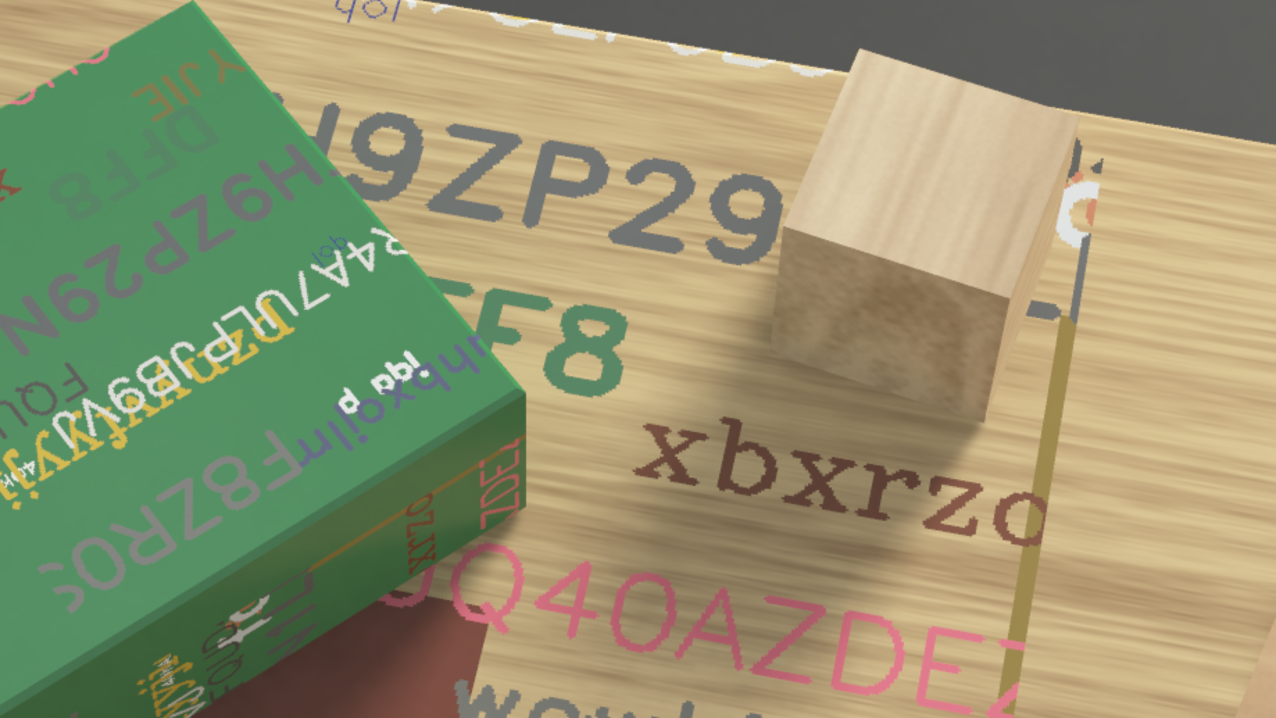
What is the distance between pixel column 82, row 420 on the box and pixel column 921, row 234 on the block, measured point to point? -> Around 10.3 centimeters
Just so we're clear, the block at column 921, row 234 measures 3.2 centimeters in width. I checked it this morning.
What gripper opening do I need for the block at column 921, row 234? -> 3.2 centimeters
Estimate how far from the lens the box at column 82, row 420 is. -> Around 42.6 centimeters
